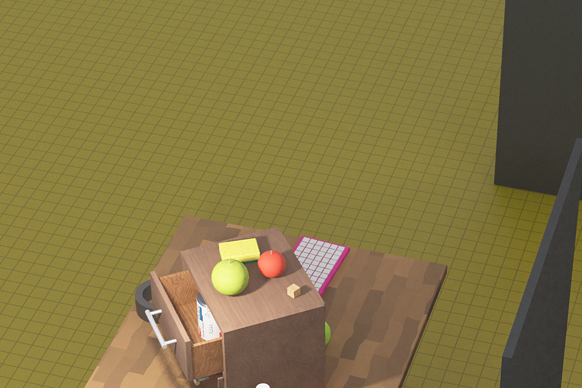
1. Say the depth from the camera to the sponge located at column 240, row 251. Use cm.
About 424 cm.
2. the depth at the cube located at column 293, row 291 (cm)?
About 413 cm.
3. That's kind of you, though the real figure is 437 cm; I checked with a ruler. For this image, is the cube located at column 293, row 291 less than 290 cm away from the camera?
Nope.
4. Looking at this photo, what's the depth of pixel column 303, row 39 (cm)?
About 704 cm.
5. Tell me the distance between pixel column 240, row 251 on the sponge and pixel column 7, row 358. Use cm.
About 145 cm.
